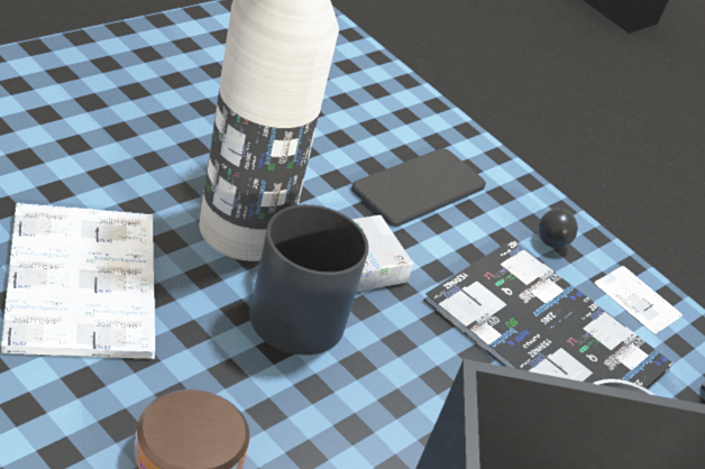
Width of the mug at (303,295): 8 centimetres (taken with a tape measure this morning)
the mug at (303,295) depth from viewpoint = 83 centimetres.
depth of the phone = 107 centimetres.
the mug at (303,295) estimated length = 13 centimetres.
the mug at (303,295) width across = 8 centimetres.
